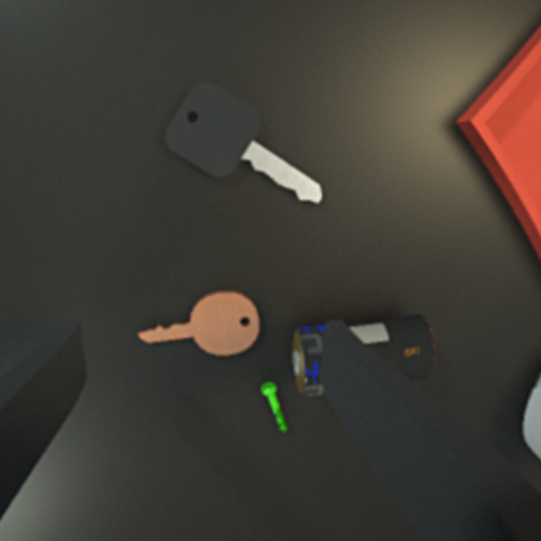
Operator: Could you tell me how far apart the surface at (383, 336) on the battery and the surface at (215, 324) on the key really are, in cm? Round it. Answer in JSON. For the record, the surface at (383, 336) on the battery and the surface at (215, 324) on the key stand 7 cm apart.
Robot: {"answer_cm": 7}
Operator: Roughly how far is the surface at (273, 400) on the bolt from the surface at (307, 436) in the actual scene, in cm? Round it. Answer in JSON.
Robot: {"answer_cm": 3}
